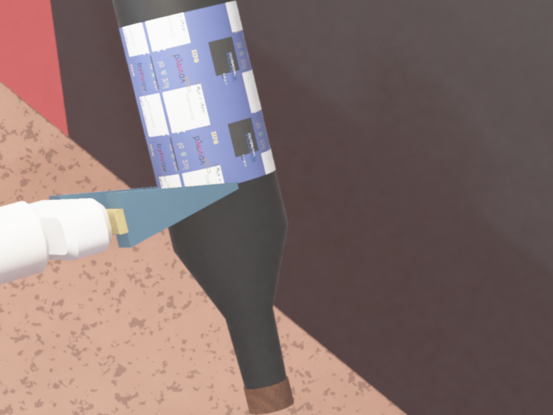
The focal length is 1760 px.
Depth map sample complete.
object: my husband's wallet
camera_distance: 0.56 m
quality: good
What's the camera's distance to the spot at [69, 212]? 1.025 m
